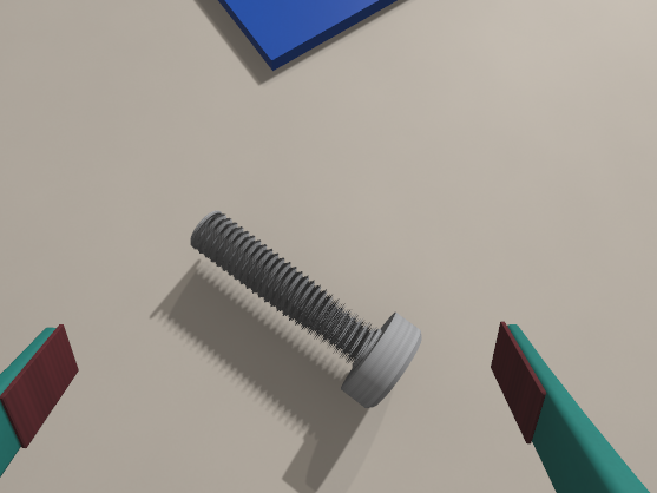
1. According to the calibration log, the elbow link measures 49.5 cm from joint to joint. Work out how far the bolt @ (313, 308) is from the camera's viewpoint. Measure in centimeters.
14.4
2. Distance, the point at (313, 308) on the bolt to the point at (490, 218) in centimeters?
8.2
